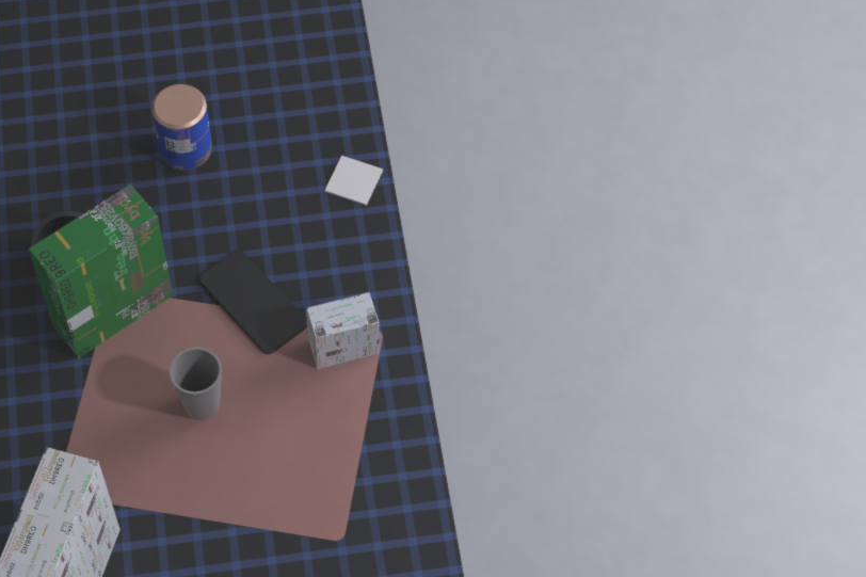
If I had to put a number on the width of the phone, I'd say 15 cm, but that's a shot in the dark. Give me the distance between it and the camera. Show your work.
True size: about 7.1 cm
Opposite edges: (233, 319), (272, 283)
Apparent size = sqrt((272 - 233)^2 + (319 - 283)^2) = 53 px
Focal length: about 1860 px
Depth = focal length * true size / apparent size = 1860 * 7.1 / 53 = 249.2 cm
